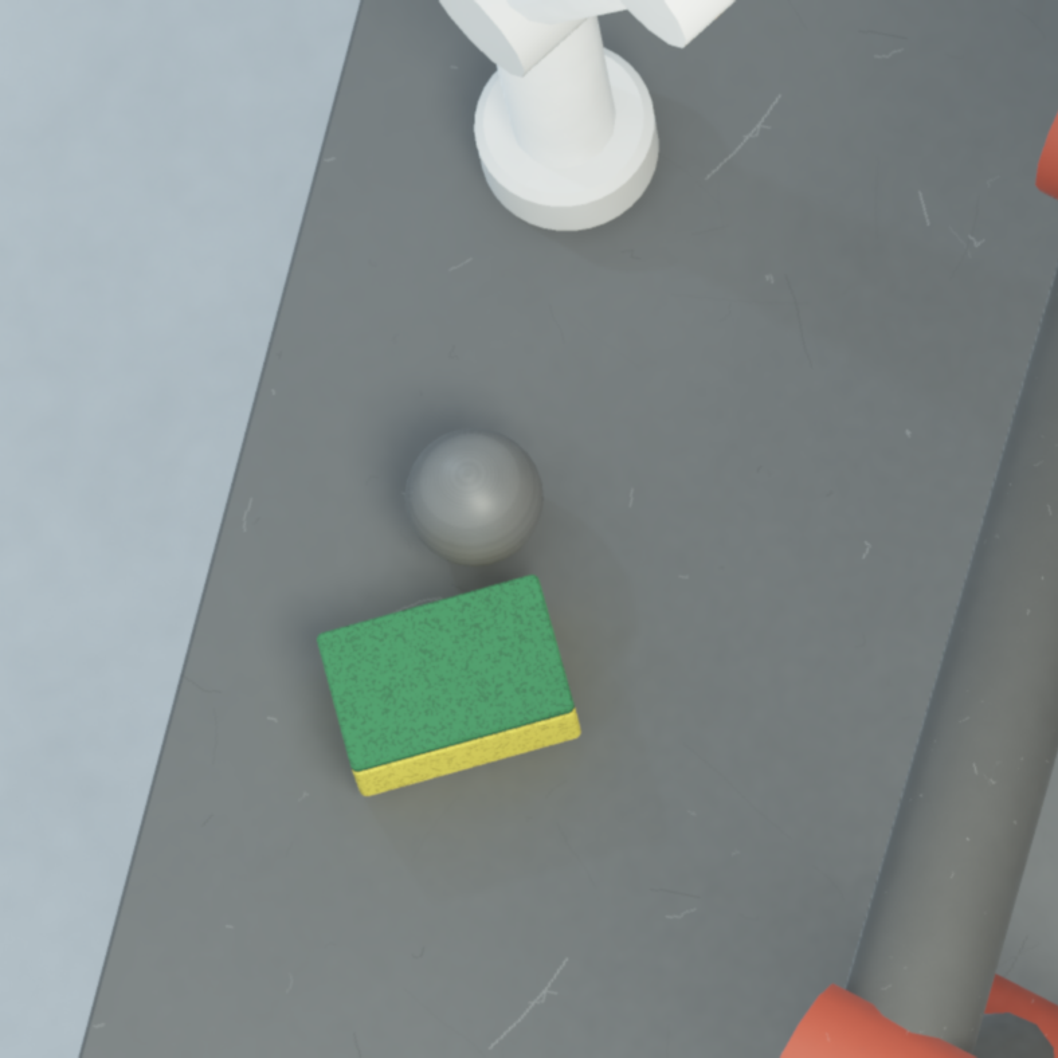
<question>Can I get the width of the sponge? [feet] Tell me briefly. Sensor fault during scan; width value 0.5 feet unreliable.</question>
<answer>Looks like 0.3 feet.</answer>
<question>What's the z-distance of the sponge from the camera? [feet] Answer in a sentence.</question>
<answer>It's roughly 10.3 feet from the lens.</answer>
